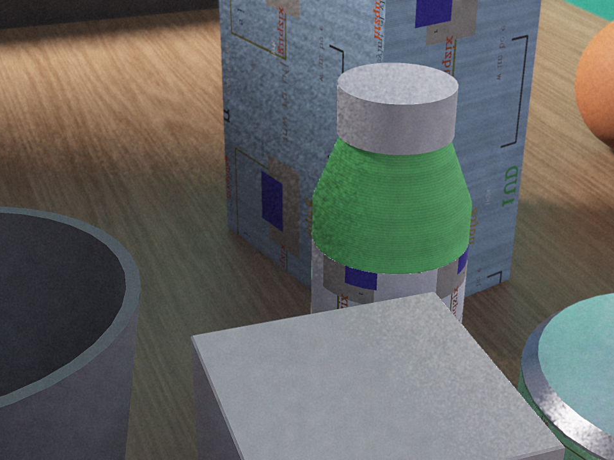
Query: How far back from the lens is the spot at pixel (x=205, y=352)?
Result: approx. 22.5 centimetres
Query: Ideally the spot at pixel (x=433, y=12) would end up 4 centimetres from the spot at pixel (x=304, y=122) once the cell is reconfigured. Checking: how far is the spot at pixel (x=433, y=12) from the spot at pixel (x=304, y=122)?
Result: approx. 6.2 centimetres
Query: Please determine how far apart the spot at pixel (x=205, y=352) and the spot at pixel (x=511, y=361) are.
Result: approx. 13.5 centimetres
